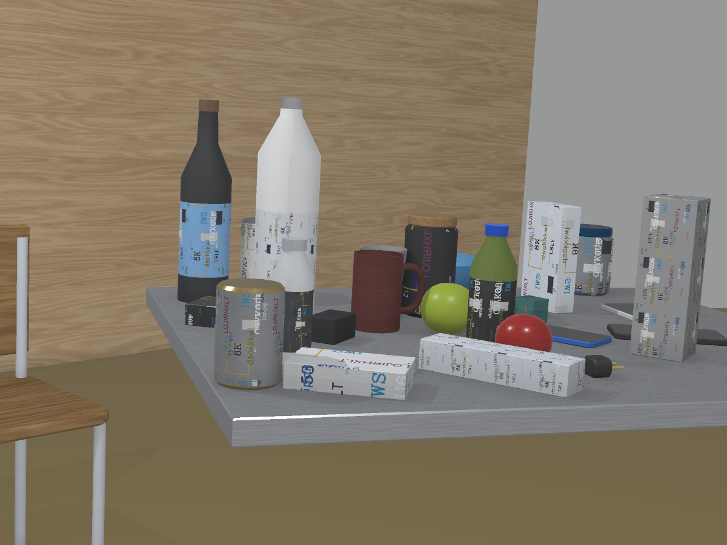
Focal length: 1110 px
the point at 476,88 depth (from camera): 21.5 ft.
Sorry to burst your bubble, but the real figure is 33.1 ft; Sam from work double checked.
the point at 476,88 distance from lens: 33.1 ft.
